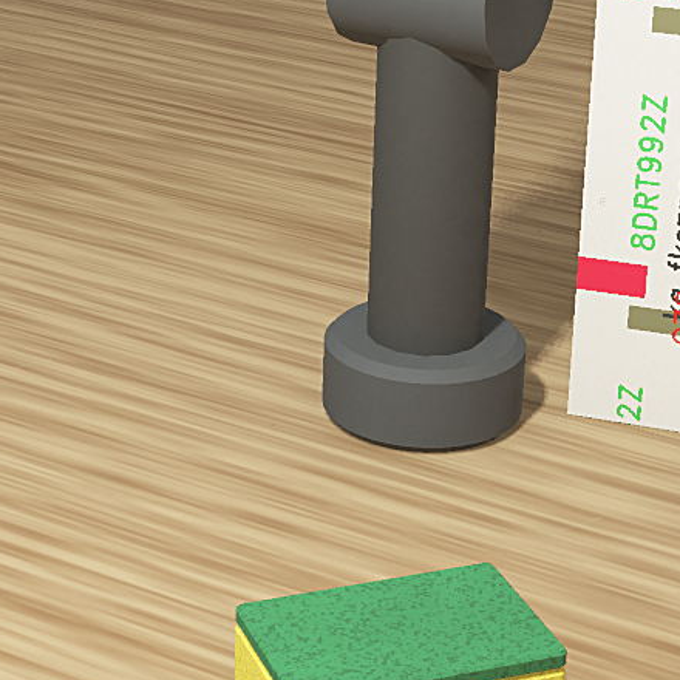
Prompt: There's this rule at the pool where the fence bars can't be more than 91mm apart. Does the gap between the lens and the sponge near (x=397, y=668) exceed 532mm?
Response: Yes.

